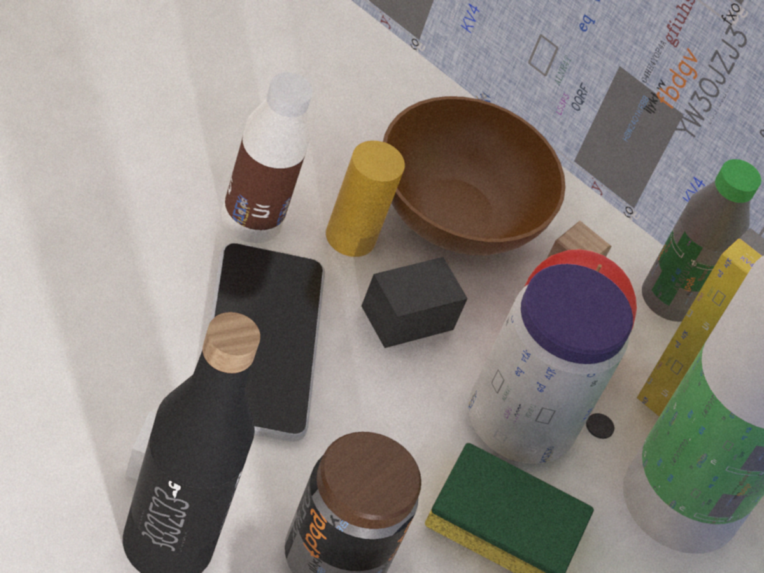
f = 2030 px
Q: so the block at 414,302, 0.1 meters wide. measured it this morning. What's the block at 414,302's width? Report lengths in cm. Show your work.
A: Actual span = 10.0 cm (as stated)
So the width is 10.0 cm.
